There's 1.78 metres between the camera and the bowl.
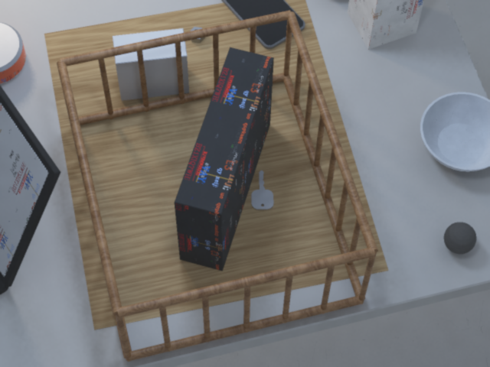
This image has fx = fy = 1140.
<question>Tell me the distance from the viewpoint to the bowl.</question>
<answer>1.78 metres.</answer>
